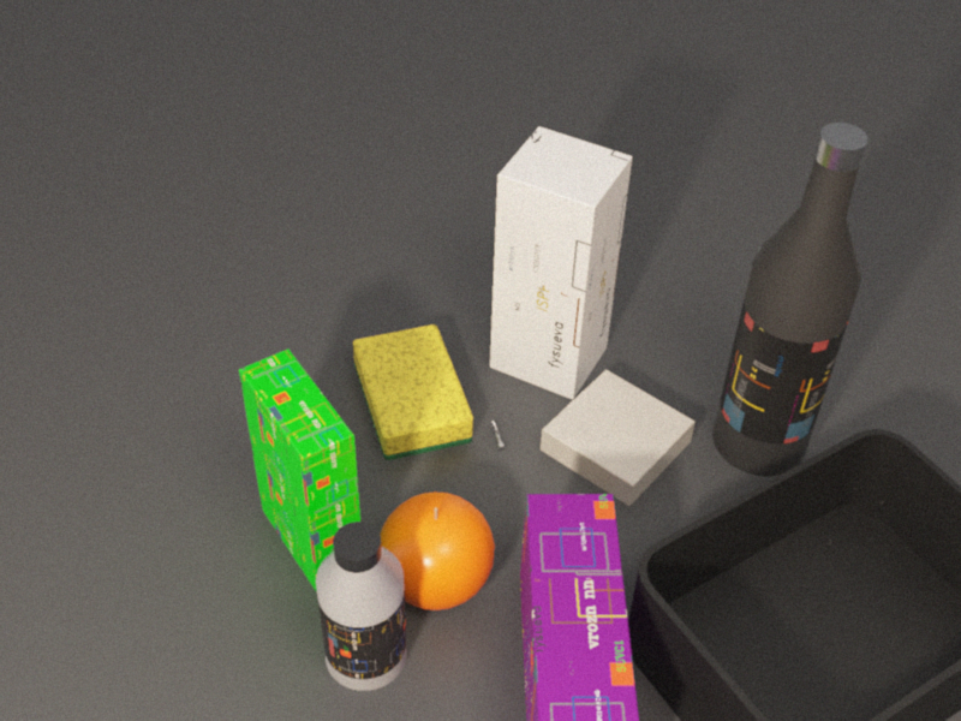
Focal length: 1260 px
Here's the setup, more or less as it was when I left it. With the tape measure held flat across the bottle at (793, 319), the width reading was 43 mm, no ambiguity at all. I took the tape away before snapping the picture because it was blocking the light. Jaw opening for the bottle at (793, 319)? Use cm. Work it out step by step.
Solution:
Real size ~ 4.3 cm, as given
There's nothing to calculate: the width is 4.3 cm.
